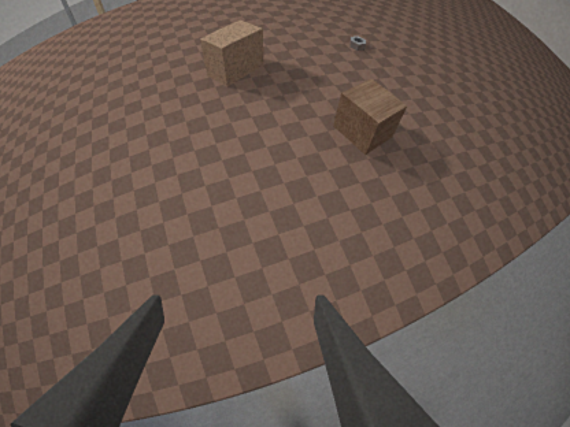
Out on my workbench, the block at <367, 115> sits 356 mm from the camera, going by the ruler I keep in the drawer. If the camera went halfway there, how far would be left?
178 mm.
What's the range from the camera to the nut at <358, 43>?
524 mm.
